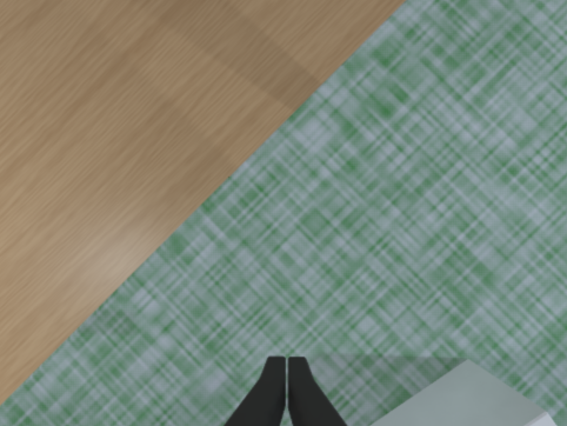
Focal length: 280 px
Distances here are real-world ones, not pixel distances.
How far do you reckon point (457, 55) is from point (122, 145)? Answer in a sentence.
In the real scene, point (457, 55) and point (122, 145) are separated by 92cm, point to point.
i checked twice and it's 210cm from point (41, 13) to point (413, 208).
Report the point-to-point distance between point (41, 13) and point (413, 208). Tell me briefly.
A string stretched from point (41, 13) to point (413, 208) would measure 210cm.
